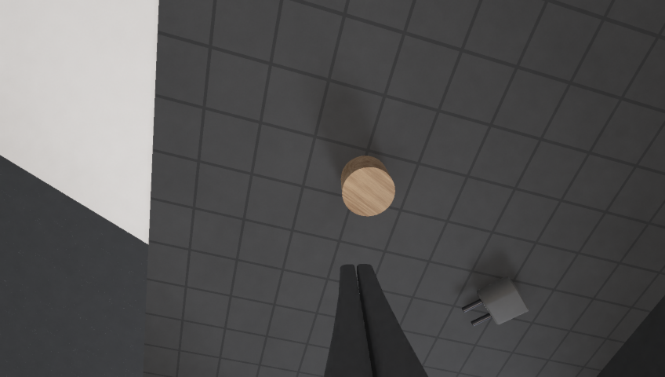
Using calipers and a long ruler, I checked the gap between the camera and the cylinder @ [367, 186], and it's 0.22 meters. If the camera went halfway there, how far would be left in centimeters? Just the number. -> 11
